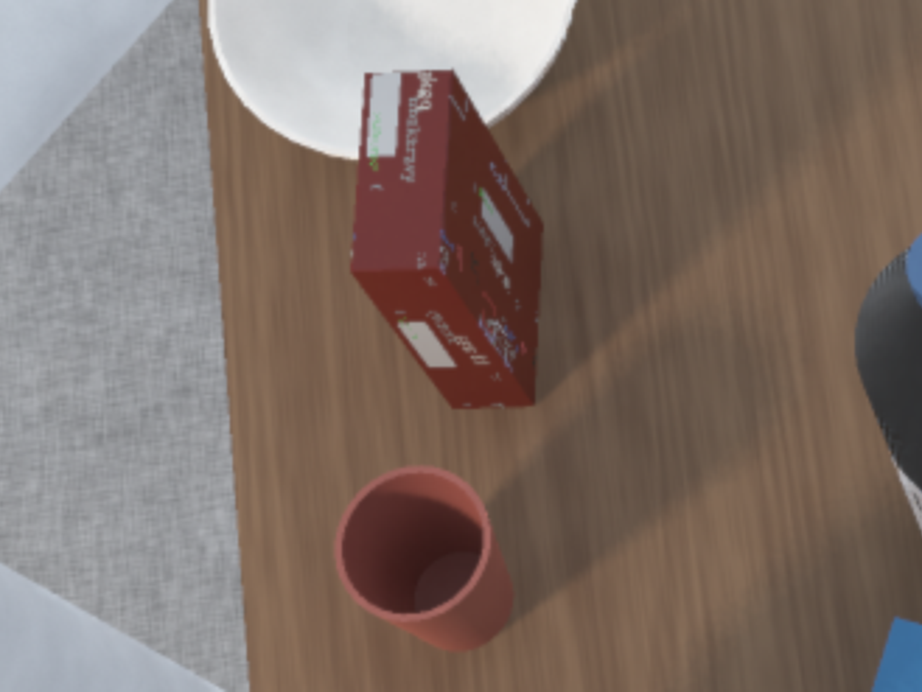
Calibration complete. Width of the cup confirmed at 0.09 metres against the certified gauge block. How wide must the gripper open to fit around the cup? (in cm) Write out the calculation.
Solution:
Physical size = 9.0 cm (given)
Answer: 9.0 cm
